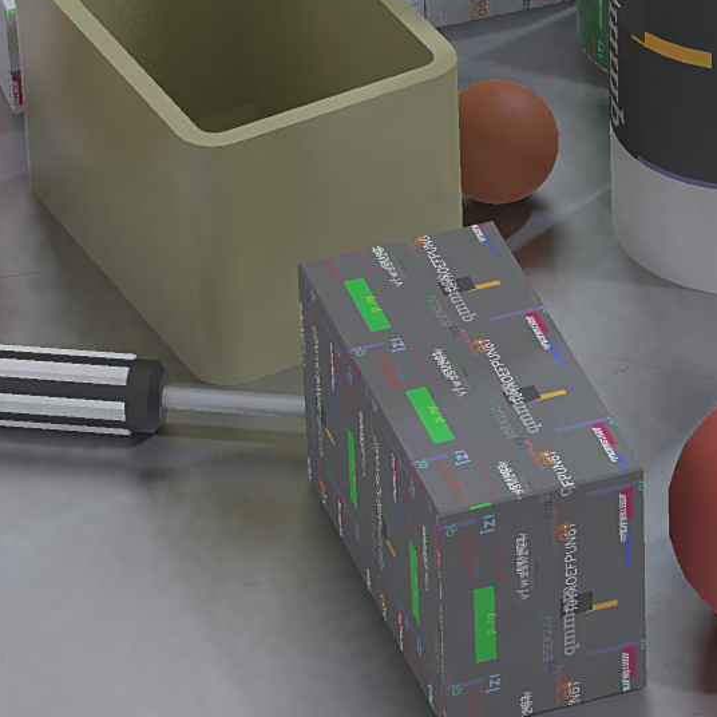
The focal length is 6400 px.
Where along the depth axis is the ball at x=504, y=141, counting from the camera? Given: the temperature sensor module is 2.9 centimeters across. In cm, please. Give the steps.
Actual span ≈ 3.1 cm
Edges: (460, 142), (557, 139)
Apparent span = √((557 − 460)² + (142 − 139)²) = 97 px
Distance = focal length × actual span / apparent span = 6400 × 3.1 / 97 = 204.5 cm
